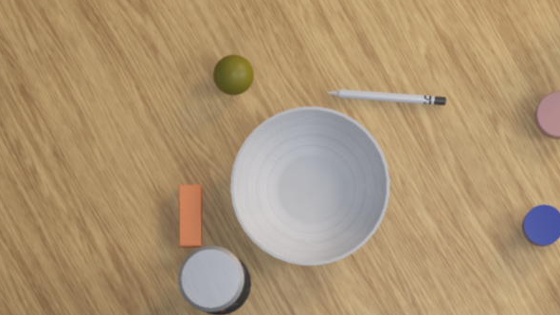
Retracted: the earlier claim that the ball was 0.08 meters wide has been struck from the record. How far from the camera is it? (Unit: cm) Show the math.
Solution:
Actual size ≈ 4.2 cm
Endpoints: (213, 74), (253, 74)
Size in pixels = 253 - 213 = 40 px
Focal length ≈ 2030 px
Distance = focal length * actual size / size in pixels = 2030 * 4.2 / 40 = 213.2 cm
